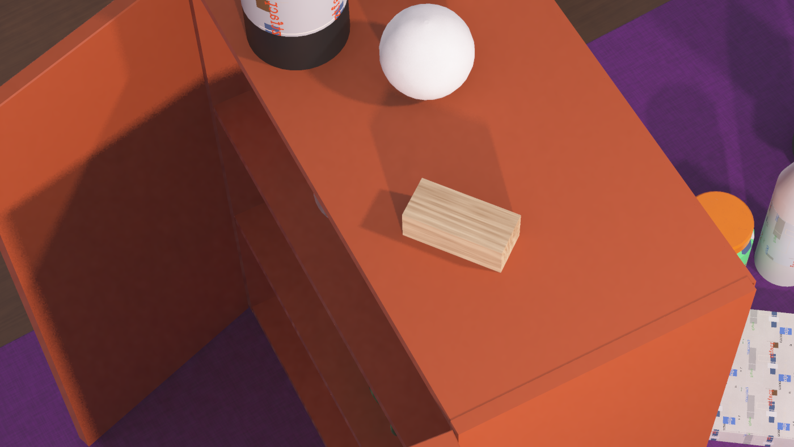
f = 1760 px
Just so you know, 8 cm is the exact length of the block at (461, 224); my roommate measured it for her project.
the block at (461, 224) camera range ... 124 cm
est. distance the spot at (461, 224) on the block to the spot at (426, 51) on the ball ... 13 cm
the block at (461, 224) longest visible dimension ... 8 cm
